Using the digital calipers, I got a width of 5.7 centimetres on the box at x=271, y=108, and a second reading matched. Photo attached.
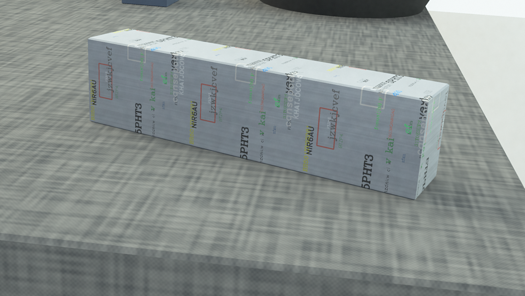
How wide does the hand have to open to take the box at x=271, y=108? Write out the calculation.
Real size ≈ 5.7 cm (from the question)
Answer: 5.7 cm
